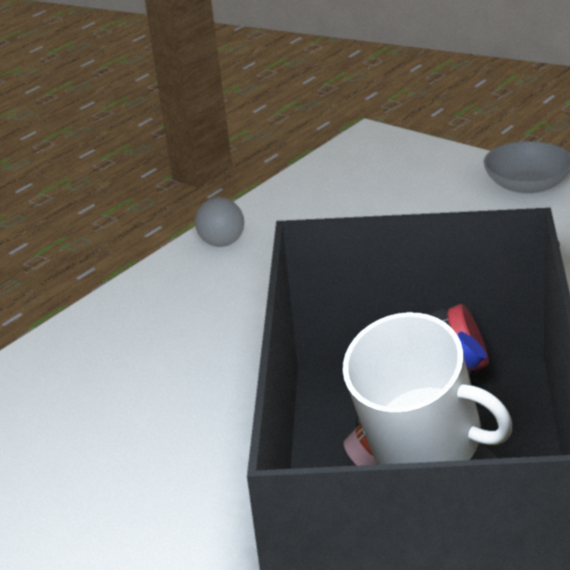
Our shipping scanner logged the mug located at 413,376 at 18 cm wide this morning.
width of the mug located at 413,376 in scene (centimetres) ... 18
